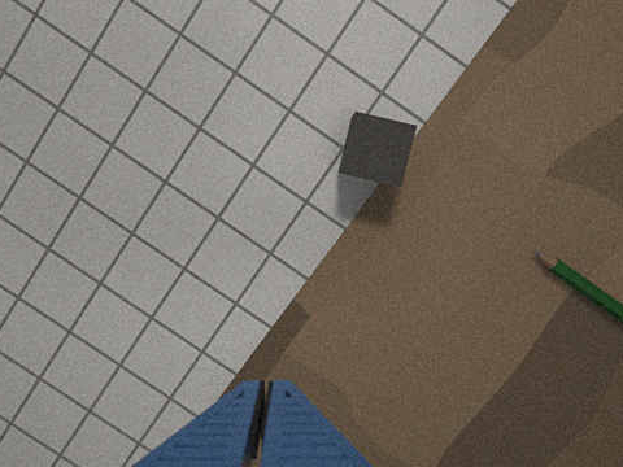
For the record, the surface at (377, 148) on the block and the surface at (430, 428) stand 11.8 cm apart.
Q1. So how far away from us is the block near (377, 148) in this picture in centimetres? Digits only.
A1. 16.4

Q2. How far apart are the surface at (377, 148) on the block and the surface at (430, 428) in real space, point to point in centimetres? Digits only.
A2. 11.8

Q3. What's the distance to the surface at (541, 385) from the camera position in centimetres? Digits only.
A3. 19.7

